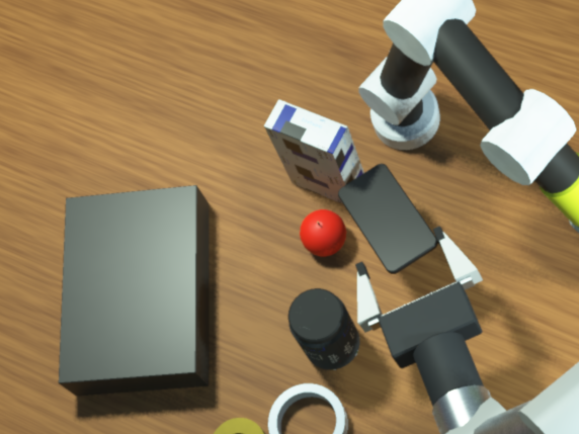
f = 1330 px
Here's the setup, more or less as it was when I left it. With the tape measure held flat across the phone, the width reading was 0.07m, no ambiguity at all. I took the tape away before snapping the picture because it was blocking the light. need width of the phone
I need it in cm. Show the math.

Actual span = 7.0 cm (your figure)
No estimate is needed, so the answer is 7.0 cm.
